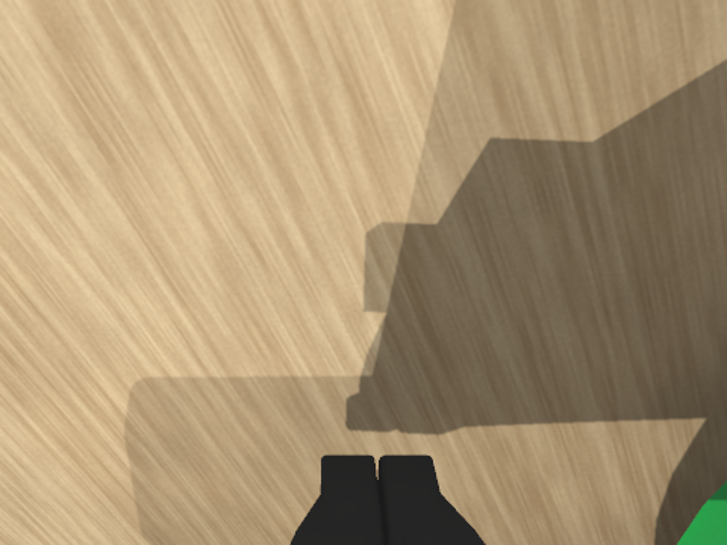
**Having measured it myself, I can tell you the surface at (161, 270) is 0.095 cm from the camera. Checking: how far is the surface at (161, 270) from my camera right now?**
0.095 cm can't be right. It looks like about 0.095 m.

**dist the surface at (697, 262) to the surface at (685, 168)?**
0.017 m

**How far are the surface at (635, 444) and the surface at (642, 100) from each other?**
0.069 m

